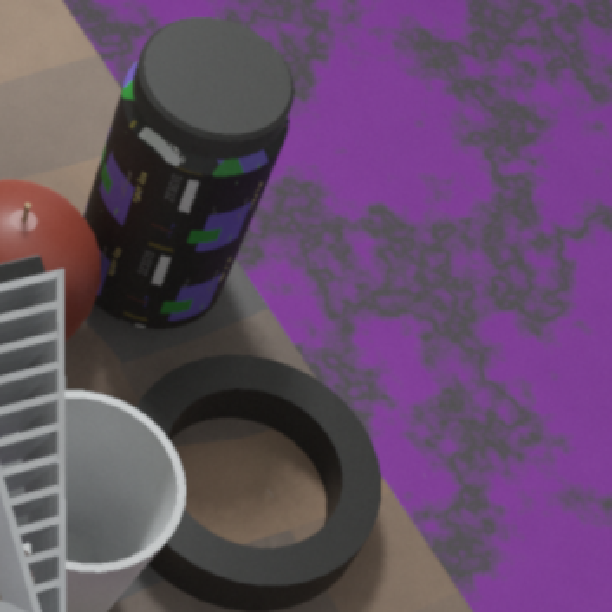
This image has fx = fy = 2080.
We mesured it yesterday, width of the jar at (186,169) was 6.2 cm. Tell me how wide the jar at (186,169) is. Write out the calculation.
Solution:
Real size ~ 6.2 cm, as given
Answer: 6.2 cm
